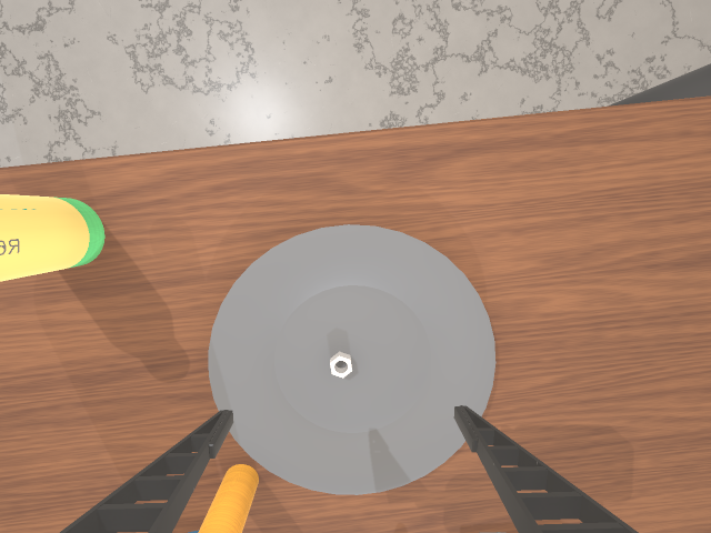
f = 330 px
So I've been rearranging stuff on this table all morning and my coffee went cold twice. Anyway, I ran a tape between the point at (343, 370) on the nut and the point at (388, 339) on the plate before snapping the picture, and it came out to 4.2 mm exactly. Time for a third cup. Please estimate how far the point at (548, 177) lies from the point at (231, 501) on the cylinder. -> about 33.6 cm
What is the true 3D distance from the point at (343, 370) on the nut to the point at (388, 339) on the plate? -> About 4.2 cm, going by the photo. Is 4.2 mm a typo?
